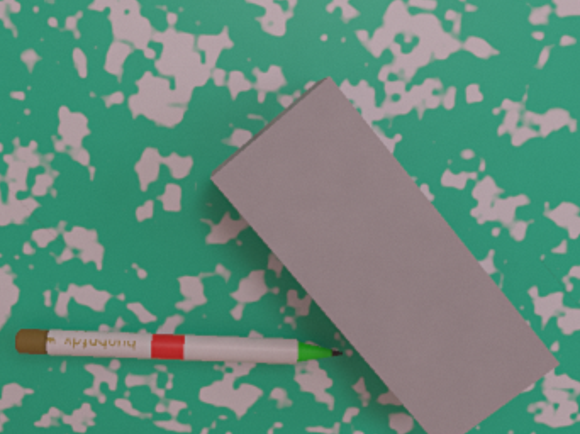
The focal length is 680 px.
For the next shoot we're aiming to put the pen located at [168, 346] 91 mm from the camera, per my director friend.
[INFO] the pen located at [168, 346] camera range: 205 mm
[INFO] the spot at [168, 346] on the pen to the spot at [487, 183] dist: 109 mm
